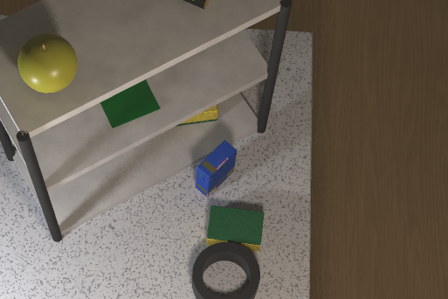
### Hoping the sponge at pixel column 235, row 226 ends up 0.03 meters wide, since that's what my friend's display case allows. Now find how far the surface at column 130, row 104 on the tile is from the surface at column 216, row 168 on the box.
Approximately 0.19 meters.

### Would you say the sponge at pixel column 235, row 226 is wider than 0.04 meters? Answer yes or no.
Yes.

